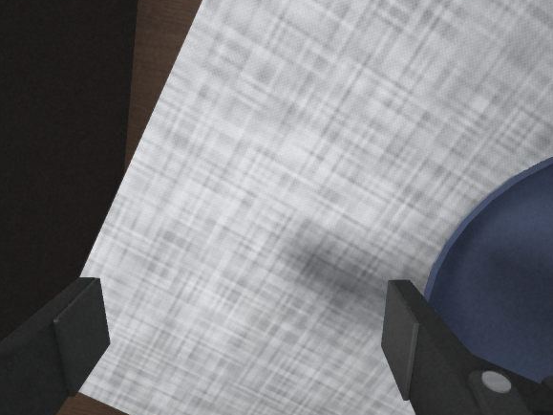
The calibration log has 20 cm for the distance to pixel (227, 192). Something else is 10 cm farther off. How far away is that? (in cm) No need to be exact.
30 cm
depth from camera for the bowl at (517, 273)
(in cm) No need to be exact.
21 cm
